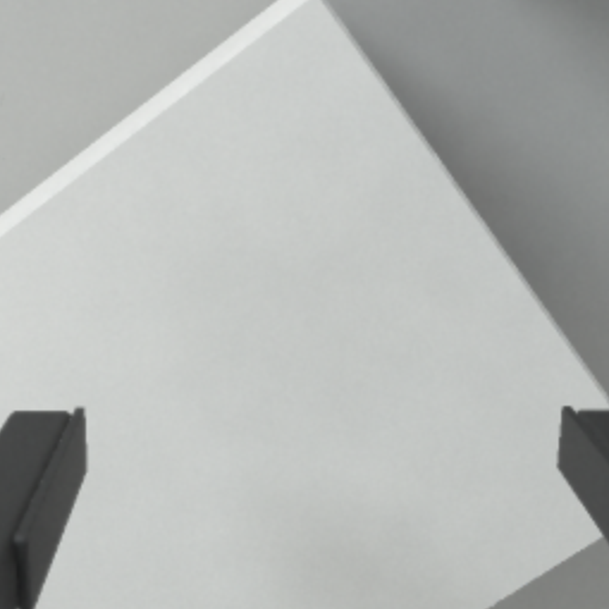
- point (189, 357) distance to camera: 16 cm
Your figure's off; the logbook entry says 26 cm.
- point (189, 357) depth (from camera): 26 cm
